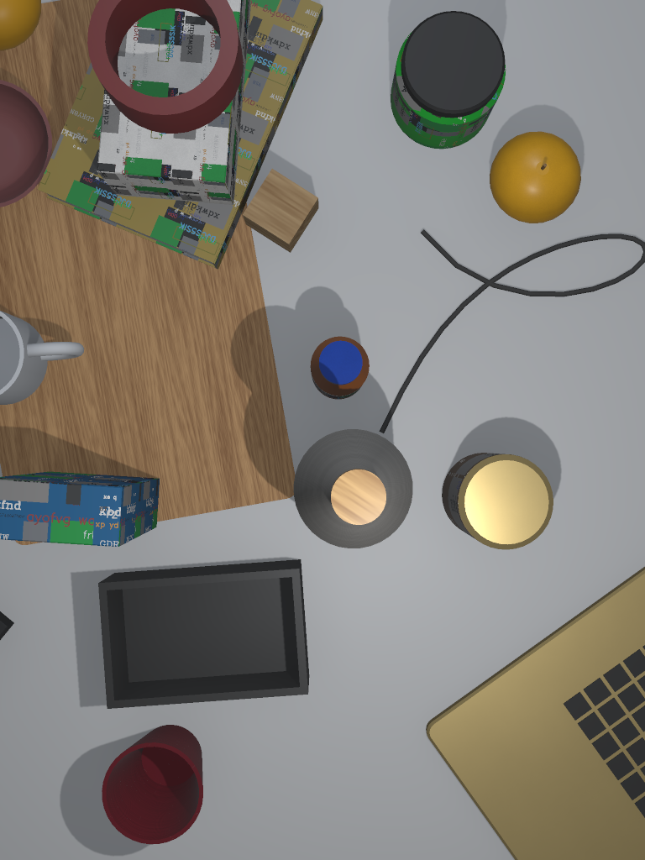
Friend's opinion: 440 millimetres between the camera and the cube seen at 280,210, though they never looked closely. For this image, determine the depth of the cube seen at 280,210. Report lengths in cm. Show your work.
Real size ≈ 4.6 cm
Opposite edges: (255, 194), (306, 226)
Size in pixels = √((306 - 255)² + (226 - 194)²) = 60 px
Focal length ≈ 1210 px
Distance = focal length · real size / size in pixels = 1210 · 4.6 / 60 = 92.8 cm
